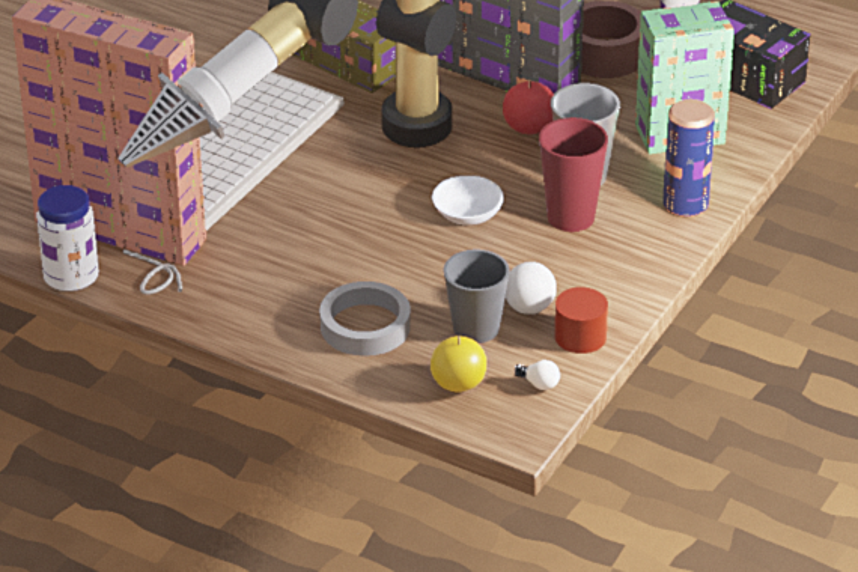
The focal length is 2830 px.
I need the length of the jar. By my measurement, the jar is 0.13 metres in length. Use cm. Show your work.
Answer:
Actual size = 13.0 cm (from the question)
Answer: 13.0 cm
